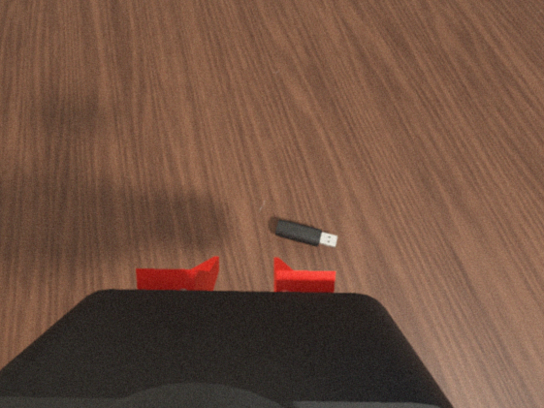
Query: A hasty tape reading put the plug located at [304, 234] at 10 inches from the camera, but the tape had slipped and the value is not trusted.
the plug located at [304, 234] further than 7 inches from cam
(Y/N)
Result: Y
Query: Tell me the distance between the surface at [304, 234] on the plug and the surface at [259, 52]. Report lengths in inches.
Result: 8
